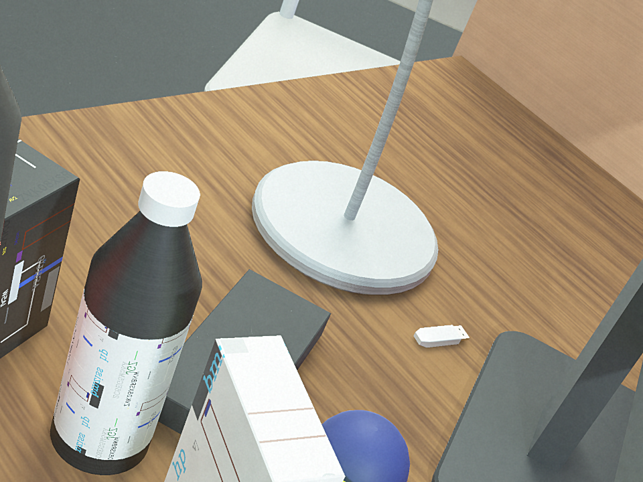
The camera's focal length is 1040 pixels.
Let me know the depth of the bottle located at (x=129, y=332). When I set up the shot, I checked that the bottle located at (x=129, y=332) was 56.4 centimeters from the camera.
56.4 centimeters
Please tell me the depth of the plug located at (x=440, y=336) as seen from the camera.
about 83.4 centimeters
